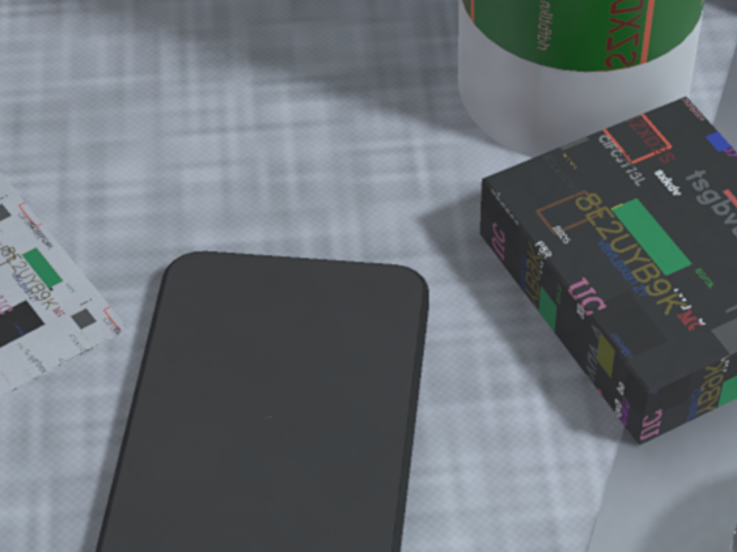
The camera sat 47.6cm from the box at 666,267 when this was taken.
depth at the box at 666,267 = 47.6cm
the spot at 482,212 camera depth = 51cm
